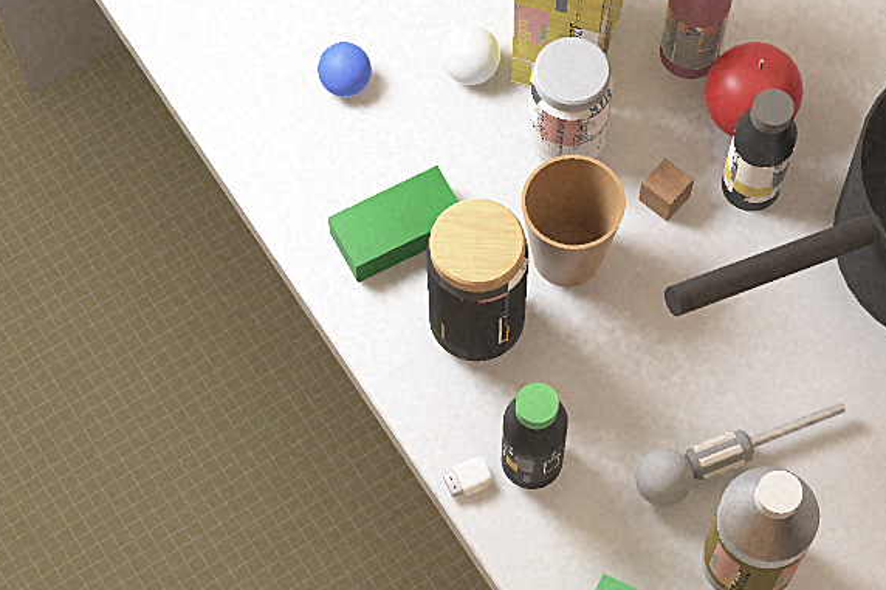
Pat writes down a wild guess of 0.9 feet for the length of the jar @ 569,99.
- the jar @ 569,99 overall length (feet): 0.3
